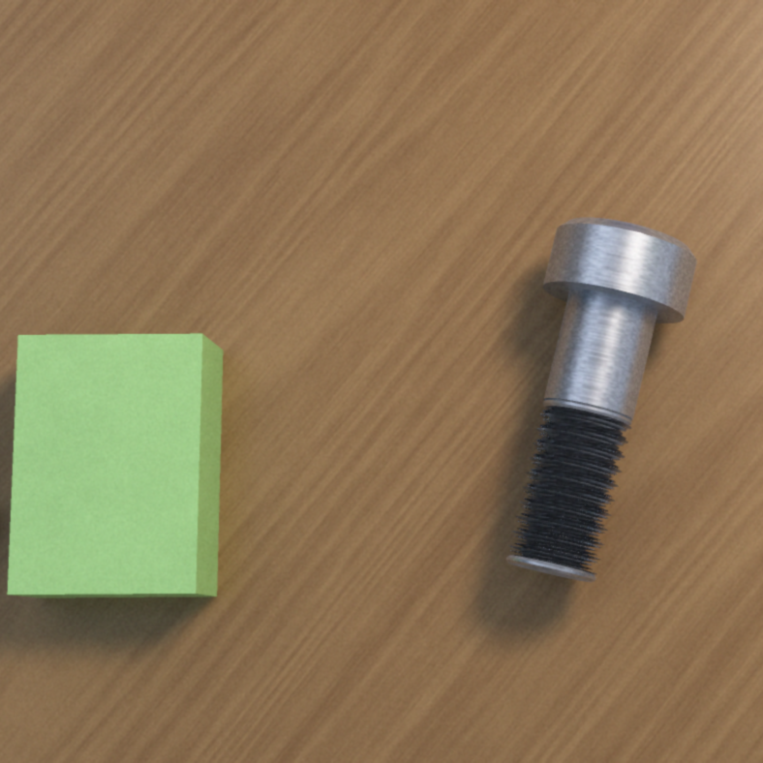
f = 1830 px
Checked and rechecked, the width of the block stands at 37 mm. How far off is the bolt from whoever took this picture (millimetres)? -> 334
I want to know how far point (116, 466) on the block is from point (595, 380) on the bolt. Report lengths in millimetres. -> 89
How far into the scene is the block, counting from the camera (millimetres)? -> 335
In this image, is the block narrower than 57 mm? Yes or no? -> yes
